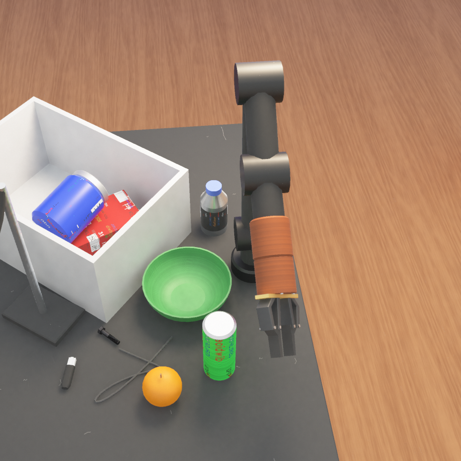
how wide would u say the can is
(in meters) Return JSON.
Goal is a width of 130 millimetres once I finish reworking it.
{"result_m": 0.051}
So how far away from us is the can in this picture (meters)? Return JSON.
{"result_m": 1.049}
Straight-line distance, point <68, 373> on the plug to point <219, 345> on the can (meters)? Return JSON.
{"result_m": 0.269}
